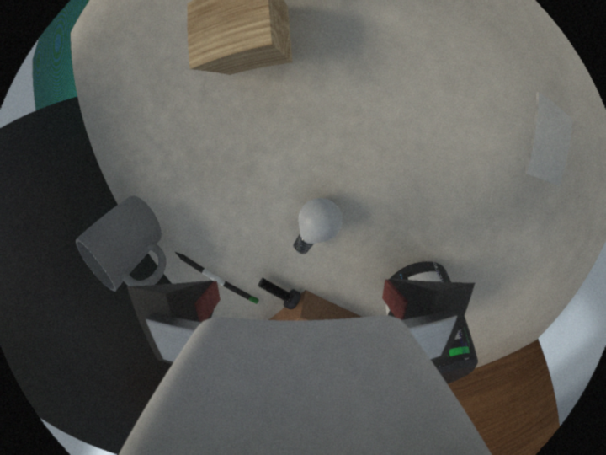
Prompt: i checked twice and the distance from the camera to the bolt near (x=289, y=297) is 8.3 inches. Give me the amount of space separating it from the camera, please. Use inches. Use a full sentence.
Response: The z-distance from the camera to the bolt near (x=289, y=297) is 8.3 inches.

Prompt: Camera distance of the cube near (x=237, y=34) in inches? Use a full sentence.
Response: The cube near (x=237, y=34) has a depth from the camera of 2.4 inches.

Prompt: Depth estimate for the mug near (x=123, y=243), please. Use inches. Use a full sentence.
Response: Measured from the camera, the mug near (x=123, y=243) is 5.9 inches away.

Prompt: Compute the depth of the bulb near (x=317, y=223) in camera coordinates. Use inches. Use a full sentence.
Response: The bulb near (x=317, y=223) has a depth from the camera of 5.2 inches.

